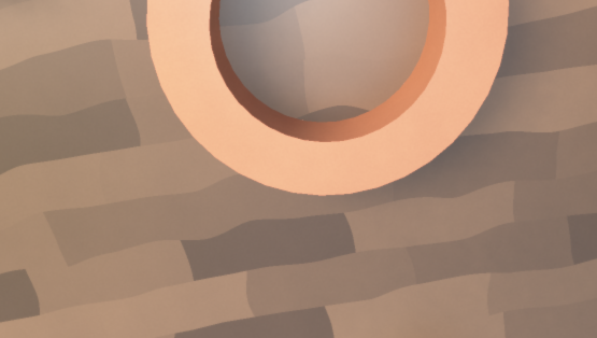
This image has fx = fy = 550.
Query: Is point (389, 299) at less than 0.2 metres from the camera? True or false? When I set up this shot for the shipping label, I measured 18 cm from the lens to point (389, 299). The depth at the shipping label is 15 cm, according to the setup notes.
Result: True
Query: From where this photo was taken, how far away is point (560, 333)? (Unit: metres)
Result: 0.185
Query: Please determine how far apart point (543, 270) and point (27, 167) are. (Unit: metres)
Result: 0.162
